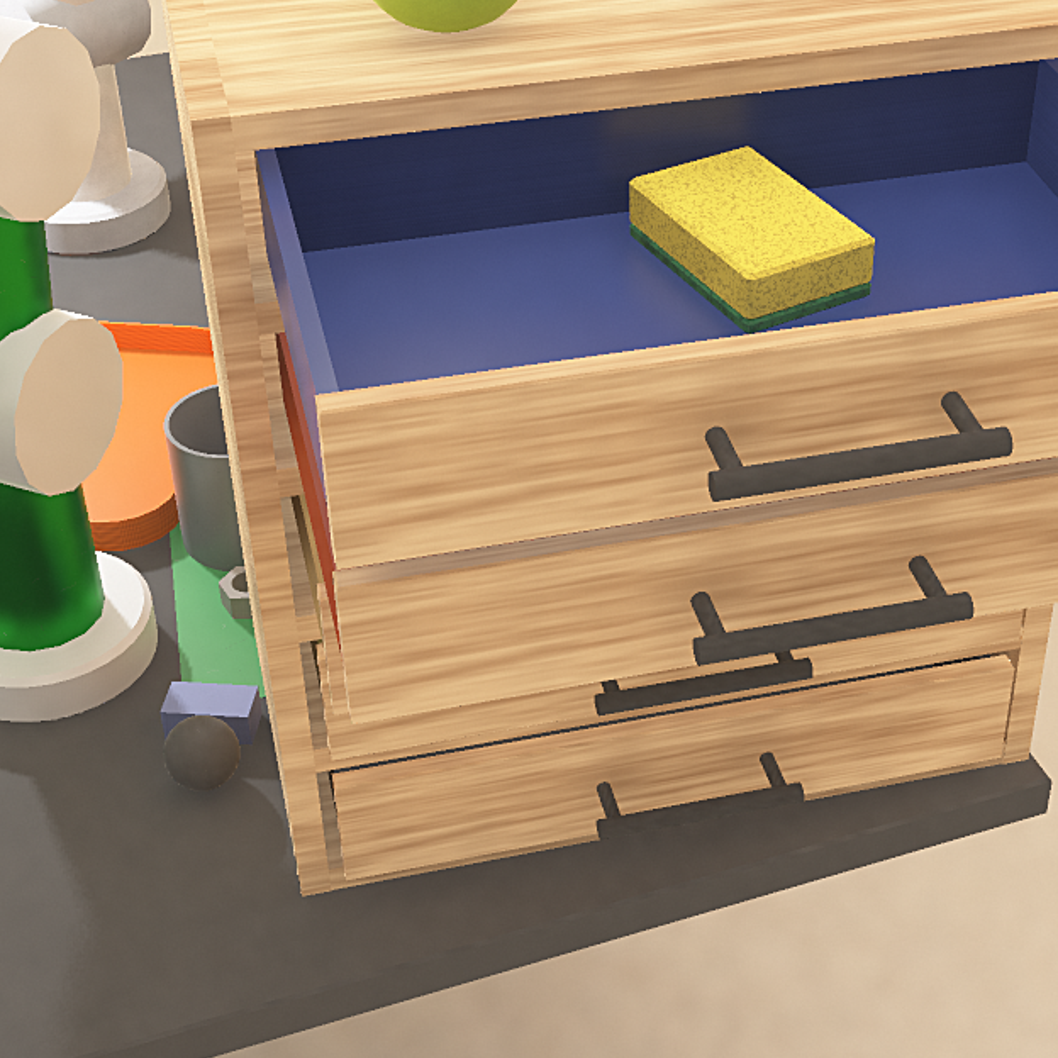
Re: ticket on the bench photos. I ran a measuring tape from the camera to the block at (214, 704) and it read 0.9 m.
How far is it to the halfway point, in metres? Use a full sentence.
That would be 0.45 m.
